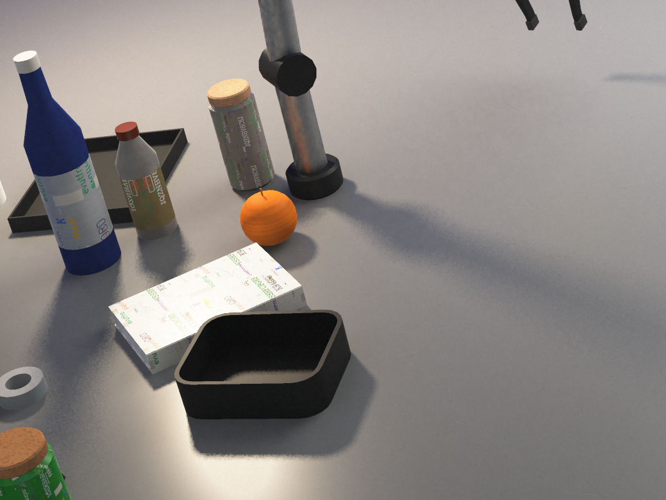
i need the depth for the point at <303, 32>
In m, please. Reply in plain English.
Maybe 2.73 m.
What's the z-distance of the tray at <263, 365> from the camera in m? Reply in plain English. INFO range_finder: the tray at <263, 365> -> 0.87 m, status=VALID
It's 0.87 m away.
